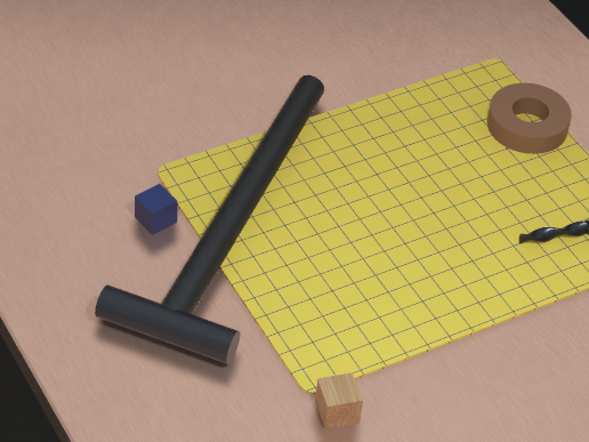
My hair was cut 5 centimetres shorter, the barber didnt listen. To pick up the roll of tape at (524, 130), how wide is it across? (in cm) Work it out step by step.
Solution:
Distance ≈ 152.2 cm
Endpoints: (490, 108), (567, 128)
Span in pixels = √((567 - 490)² + (128 - 108)²) = 80 px
Focal length ≈ 1770 px
Physical span = distance · span in pixels / focal length = 152.2 · 80 / 1770 = 6.9 cm
